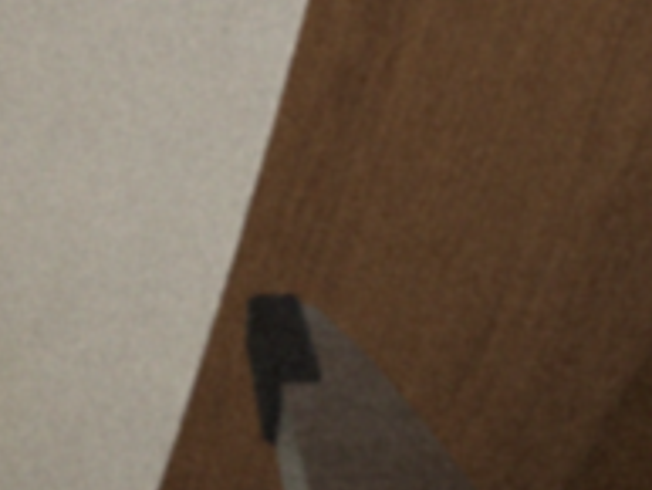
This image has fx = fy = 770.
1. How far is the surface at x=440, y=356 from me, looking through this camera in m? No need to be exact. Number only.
1.23
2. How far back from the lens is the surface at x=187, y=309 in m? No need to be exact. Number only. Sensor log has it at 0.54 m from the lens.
0.54
